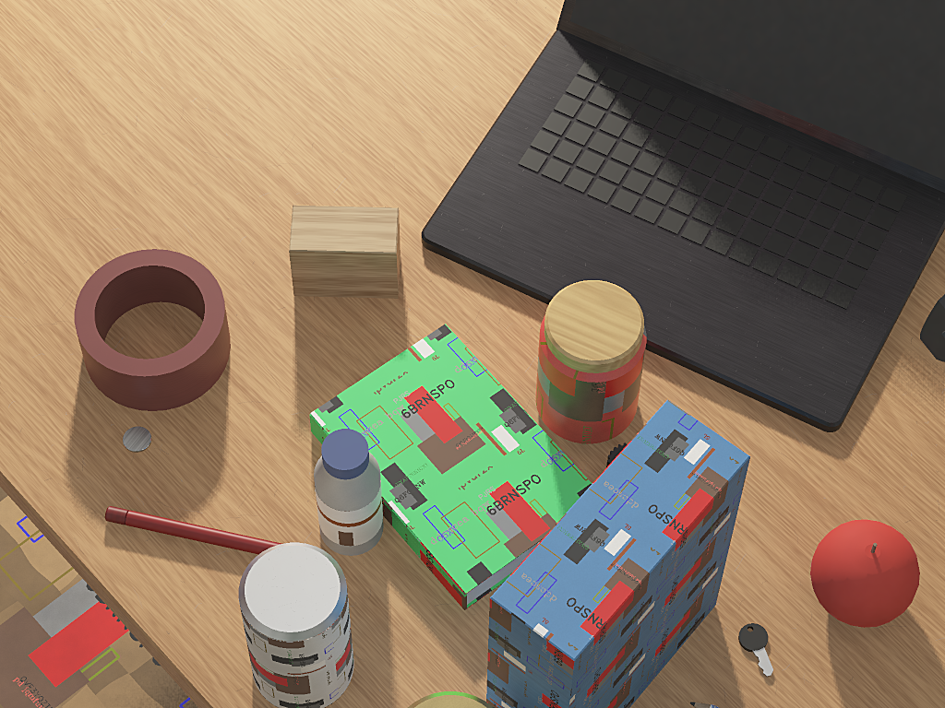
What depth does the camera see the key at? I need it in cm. About 151 centimetres.
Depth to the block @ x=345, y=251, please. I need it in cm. About 160 centimetres.
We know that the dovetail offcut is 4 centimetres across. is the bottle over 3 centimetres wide Yes.
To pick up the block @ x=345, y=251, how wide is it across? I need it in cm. About 8 centimetres.
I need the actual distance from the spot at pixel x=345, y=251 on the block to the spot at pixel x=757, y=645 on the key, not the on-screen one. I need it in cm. About 39 centimetres.
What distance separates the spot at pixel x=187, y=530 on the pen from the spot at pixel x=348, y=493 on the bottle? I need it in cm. About 13 centimetres.
